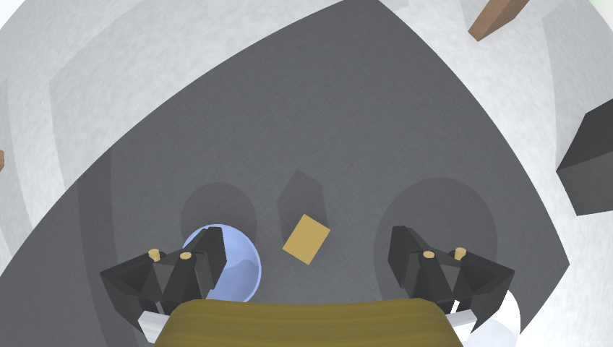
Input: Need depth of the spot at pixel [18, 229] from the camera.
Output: 96.1 cm
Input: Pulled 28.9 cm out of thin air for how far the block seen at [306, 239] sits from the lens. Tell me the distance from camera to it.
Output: 29.9 cm
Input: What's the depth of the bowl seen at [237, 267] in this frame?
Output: 31.4 cm
